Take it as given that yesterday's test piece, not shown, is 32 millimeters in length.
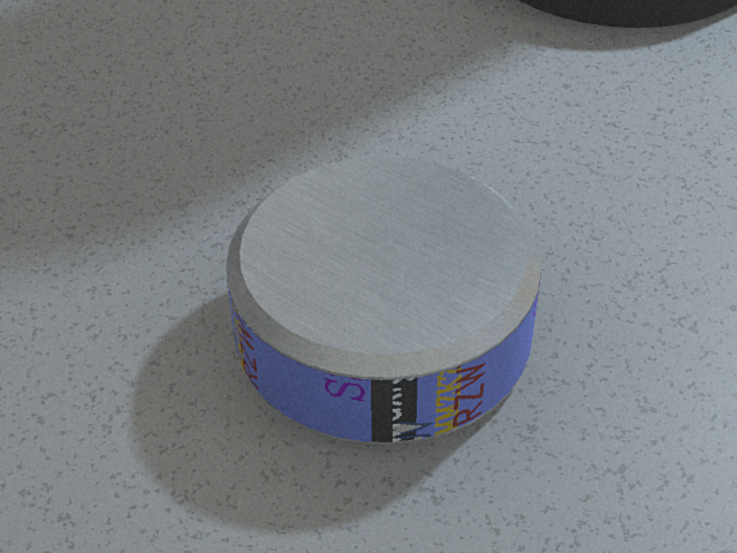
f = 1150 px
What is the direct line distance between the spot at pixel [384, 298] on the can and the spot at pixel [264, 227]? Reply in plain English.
Roughly 43 millimeters.
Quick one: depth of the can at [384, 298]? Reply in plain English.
296 millimeters, roughly.
